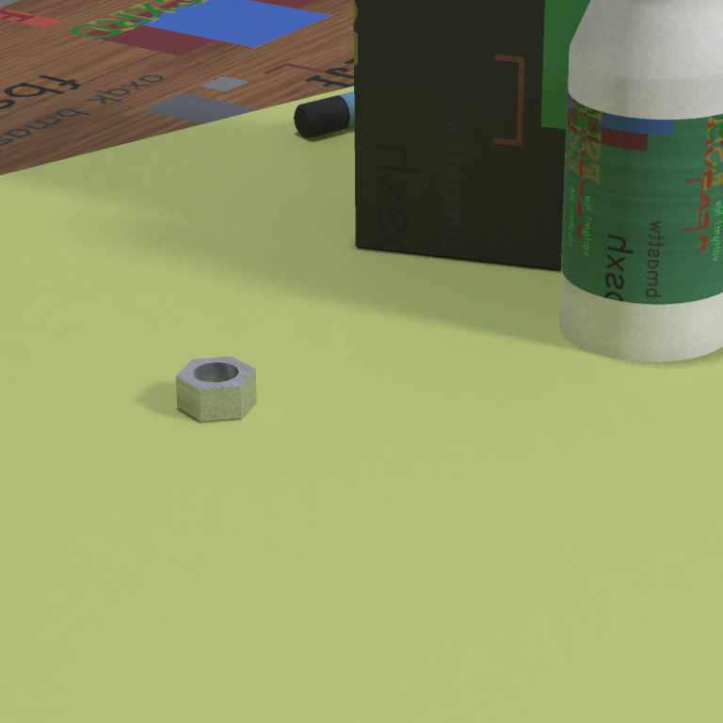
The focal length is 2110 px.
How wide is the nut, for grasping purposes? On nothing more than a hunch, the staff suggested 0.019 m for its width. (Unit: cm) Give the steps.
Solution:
Depth ≈ 48.2 cm
Edge pixels: (176, 391), (255, 386)
Span in pixels = √((255 − 176)² + (391 − 386)²) = 79 px
Physical span = depth × span in pixels ÷ focal length = 48.2 × 79 ÷ 2110 = 1.8 cm
